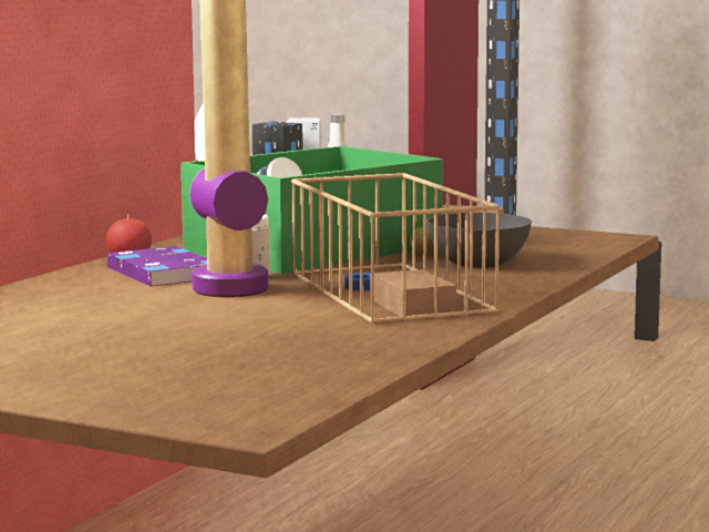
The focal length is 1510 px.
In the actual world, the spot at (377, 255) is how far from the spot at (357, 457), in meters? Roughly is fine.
1.1
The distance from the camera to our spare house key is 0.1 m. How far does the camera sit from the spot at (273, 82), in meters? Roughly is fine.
6.2
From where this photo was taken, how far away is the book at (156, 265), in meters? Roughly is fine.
2.6
